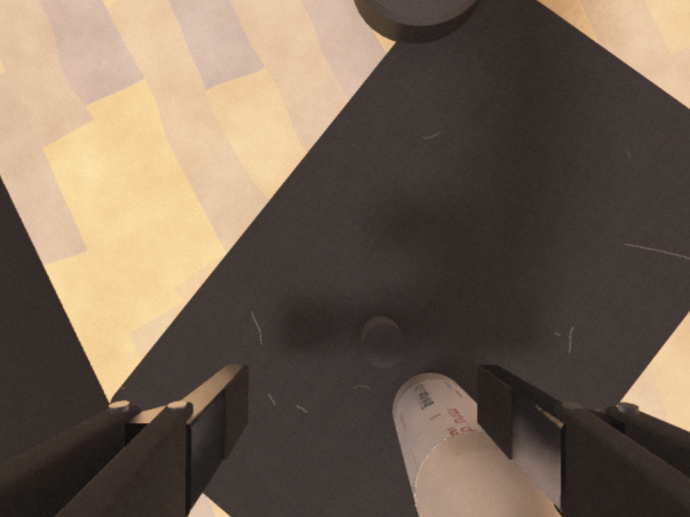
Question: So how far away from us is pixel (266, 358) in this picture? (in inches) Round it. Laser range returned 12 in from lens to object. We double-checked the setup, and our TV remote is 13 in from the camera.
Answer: 12 in

